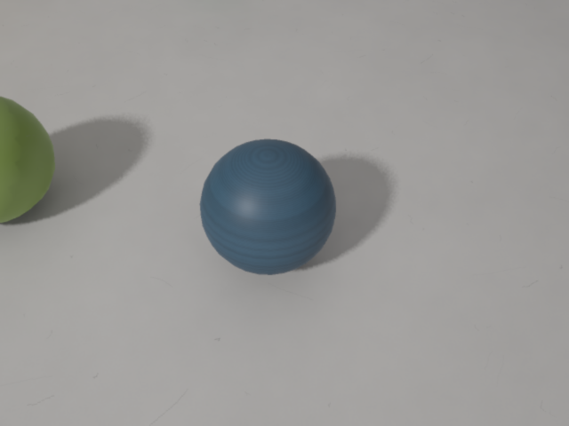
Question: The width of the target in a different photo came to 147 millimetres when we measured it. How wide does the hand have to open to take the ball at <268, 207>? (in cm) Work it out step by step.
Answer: Depth ≈ 19.1 cm
Edge pixels: (200, 207), (335, 207)
Apparent size = 335 − 200 = 135 px
Focal length ≈ 490 px
Actual size = depth × apparent size ÷ focal length = 19.1 × 135 ÷ 490 = 5.3 cm
